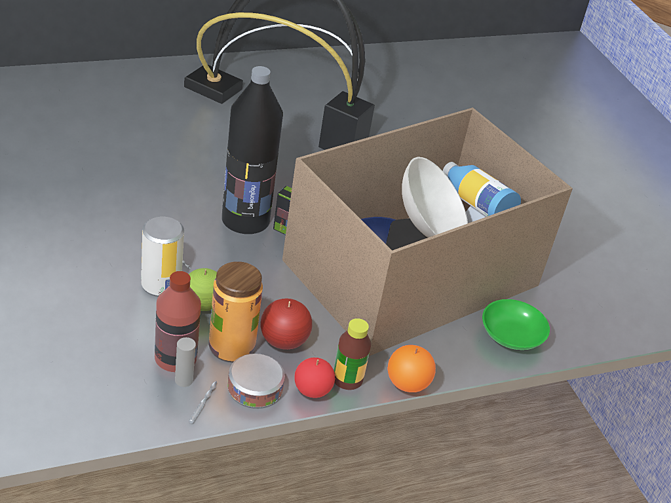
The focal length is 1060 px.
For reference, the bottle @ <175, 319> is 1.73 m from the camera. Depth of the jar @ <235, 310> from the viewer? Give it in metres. roughly 1.76 m
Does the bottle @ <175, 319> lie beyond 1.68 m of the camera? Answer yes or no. yes
